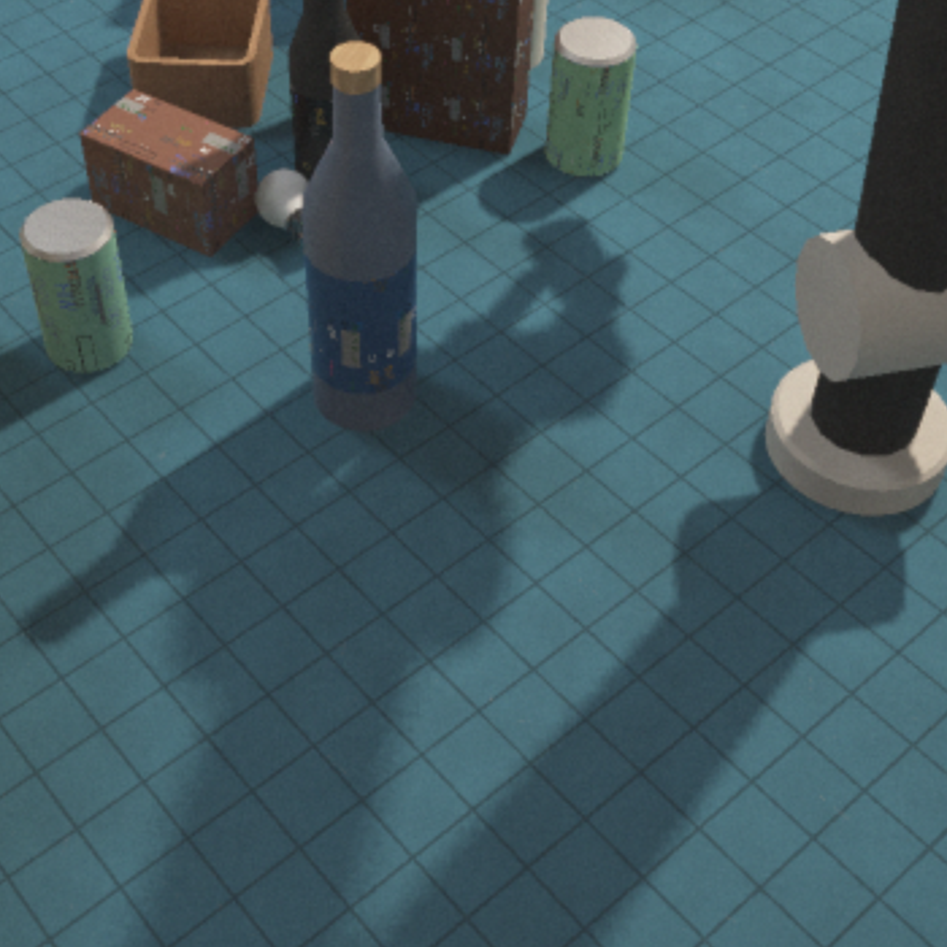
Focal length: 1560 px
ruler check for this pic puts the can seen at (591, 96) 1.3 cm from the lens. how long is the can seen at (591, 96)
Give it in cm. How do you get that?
1.3 cm can't be right, so I'll go by the picture.
Depth ≈ 128.3 cm
Edge pixels: (583, 177), (597, 18)
Size in pixels = √((597 − 583)² + (177 − 18)²) = 160 px
Actual size = depth × size in pixels / focal length = 128.3 × 160 / 1560 = 13.2 cm
